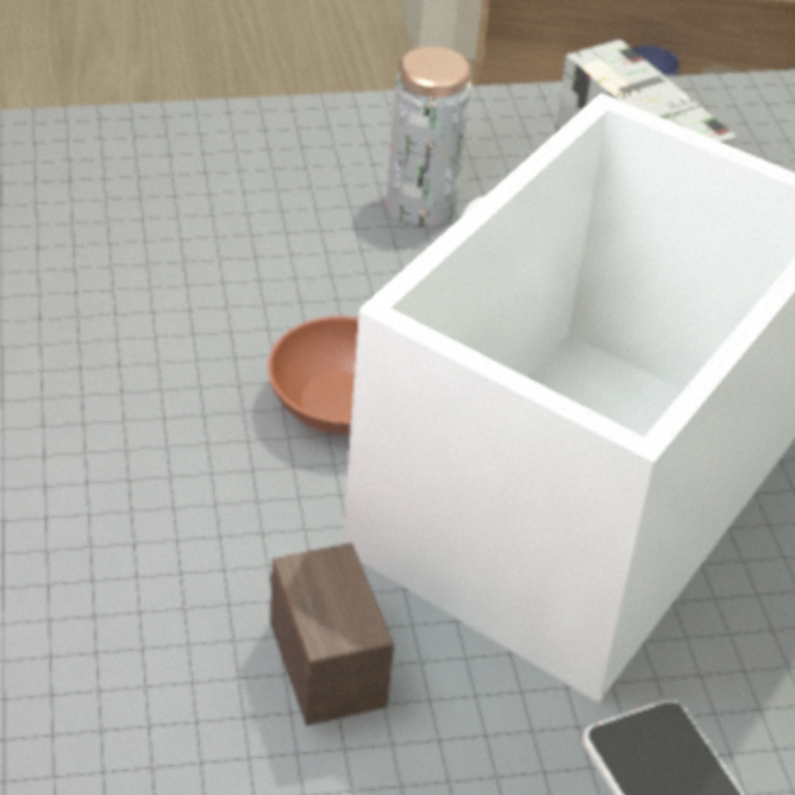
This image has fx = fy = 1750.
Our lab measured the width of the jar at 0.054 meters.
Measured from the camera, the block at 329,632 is 0.999 meters away.
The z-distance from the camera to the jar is 1.327 meters.
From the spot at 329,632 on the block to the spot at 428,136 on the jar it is 0.451 meters.
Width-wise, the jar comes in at 0.054 meters.
